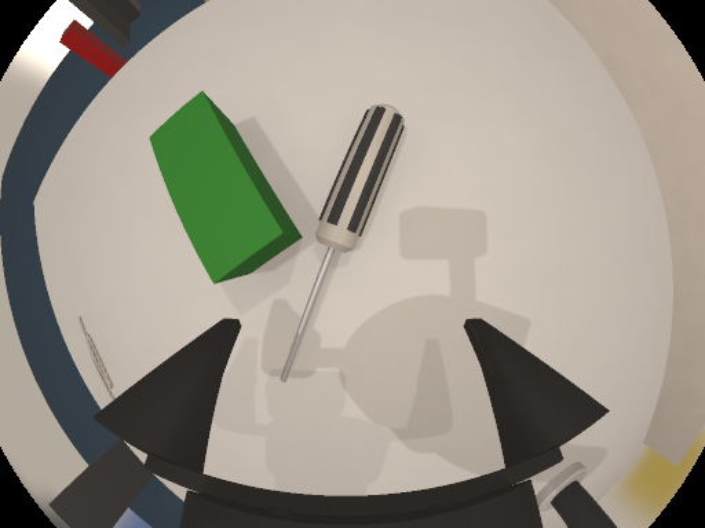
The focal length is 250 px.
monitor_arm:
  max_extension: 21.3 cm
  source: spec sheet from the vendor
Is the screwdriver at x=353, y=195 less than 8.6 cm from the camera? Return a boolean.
False

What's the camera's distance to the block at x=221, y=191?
About 8.5 cm

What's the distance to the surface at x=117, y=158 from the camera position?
About 11.9 cm

